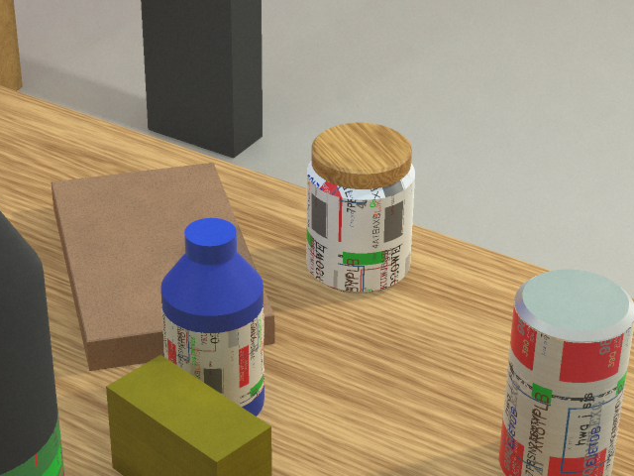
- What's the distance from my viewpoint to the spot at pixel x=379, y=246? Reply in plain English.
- About 104.2cm.
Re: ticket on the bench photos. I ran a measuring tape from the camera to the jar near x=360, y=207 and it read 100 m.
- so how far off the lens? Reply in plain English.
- It looks closer to 102.3cm, so I'd double-check that 100 m.
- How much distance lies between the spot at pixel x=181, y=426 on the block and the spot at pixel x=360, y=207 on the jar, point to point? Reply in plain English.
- ~23.2cm
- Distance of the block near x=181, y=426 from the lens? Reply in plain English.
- Estimated at 85.5cm.
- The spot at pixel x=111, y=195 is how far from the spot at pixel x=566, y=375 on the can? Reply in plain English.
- About 41.2cm, straight-line.
